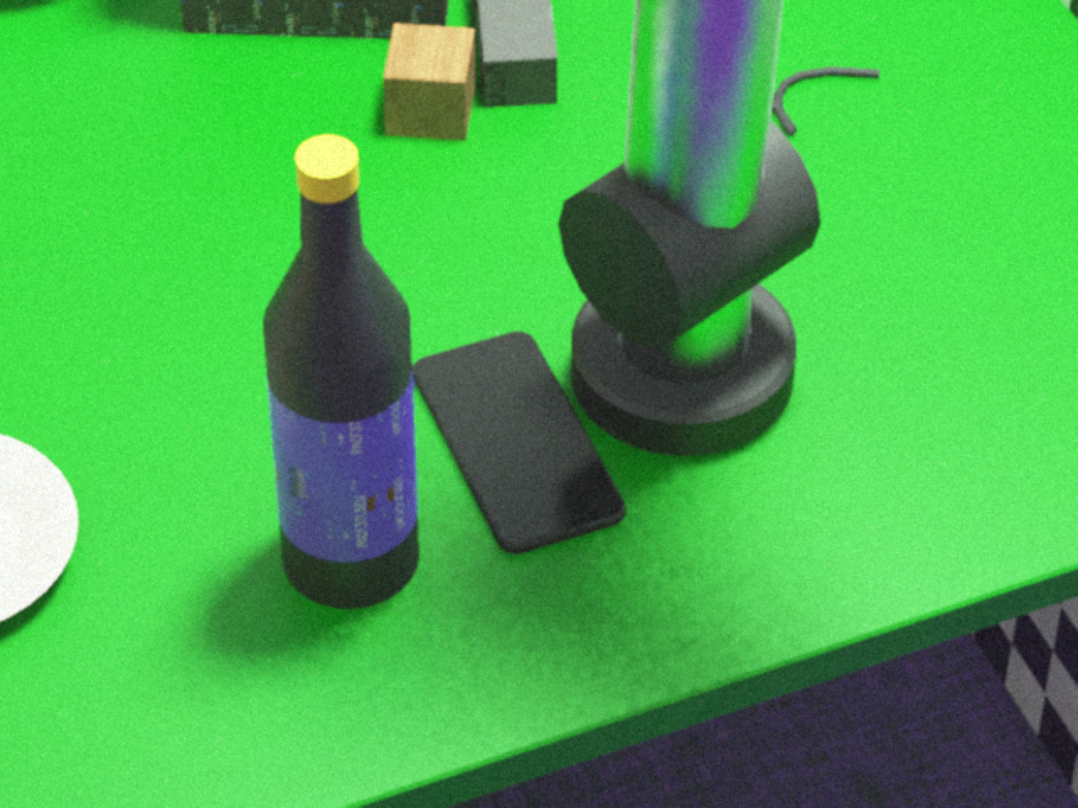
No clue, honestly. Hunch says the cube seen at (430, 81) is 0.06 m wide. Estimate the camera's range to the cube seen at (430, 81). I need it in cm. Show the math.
Physical span: about 5.4 cm
Endpoints: (384, 79), (473, 84)
Apparent span = sqrt((473 - 384)^2 + (84 - 79)^2) = 89 px
Focal length: about 3410 px
Distance = focal length * physical span / apparent span = 3410 * 5.4 / 89 = 206.9 cm
